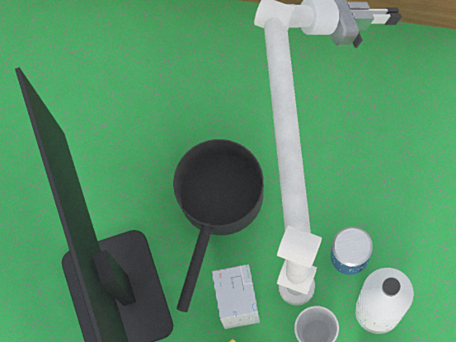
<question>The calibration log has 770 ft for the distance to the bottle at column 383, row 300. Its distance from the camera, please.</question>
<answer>I think there's been a mix-up: it looks like 6.5 ft, not 770 ft.</answer>
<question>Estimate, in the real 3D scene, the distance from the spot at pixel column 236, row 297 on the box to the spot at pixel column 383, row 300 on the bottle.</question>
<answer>0.9 ft</answer>
